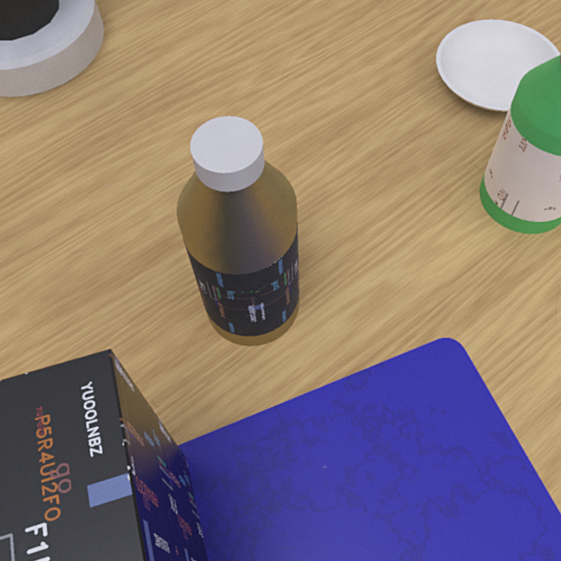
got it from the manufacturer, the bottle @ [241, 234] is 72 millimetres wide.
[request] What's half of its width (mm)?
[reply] 36 millimetres
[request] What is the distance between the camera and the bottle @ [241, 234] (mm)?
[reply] 390 millimetres
